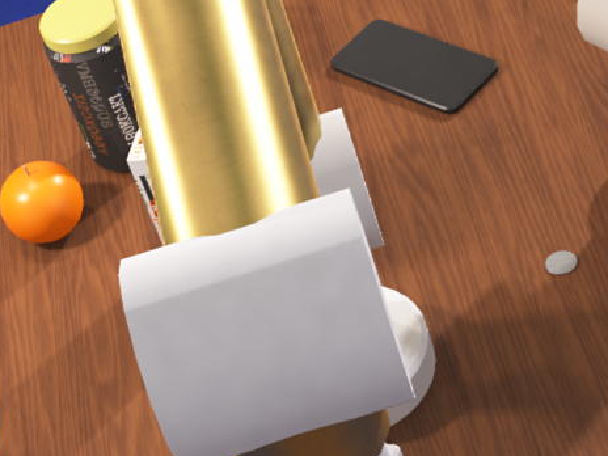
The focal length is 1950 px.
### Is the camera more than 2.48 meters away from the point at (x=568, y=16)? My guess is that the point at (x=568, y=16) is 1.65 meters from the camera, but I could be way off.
nope

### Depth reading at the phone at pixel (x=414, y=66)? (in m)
roughly 1.66 meters

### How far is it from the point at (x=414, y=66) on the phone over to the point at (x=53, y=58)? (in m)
roughly 0.31 meters

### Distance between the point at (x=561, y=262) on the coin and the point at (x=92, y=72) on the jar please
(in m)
roughly 0.41 meters

